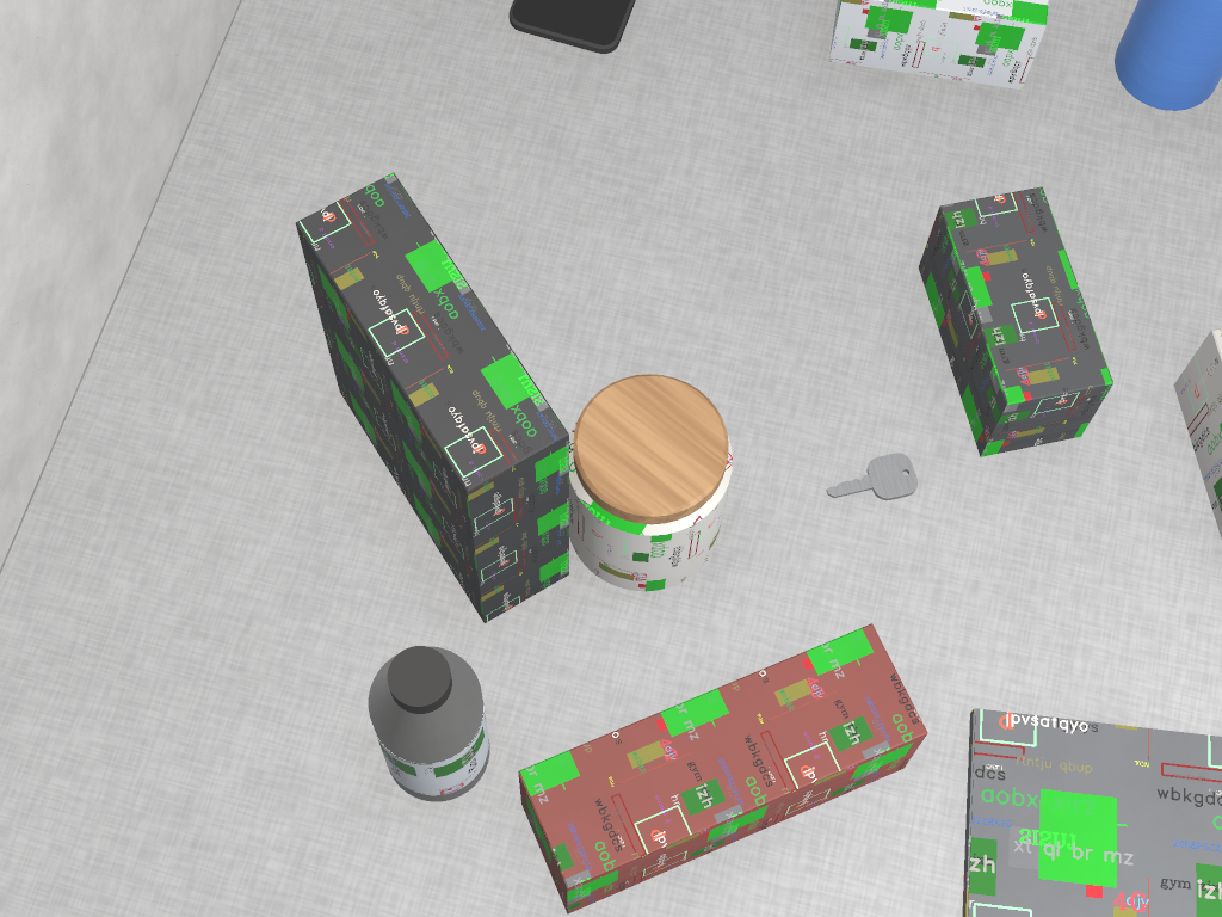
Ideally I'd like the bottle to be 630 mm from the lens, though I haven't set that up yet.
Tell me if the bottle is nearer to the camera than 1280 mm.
Yes
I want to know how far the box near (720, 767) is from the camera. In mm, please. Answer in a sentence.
I'd say 947 mm.
